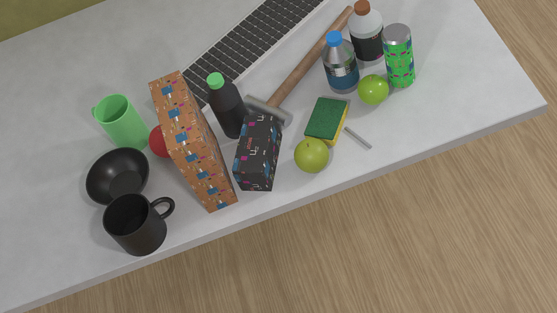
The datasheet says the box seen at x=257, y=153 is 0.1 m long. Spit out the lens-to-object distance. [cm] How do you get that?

Physical size ~ 10.0 cm (as stated)
Edge pixels: (249, 190), (264, 115)
Size in the image = sqrt((264 - 249)**2 + (190 - 115)**2) = 76 px
Focal length ~ 670 px
Depth = focal length * physical size / size in the image = 670 * 10.0 / 76 = 88.2 cm
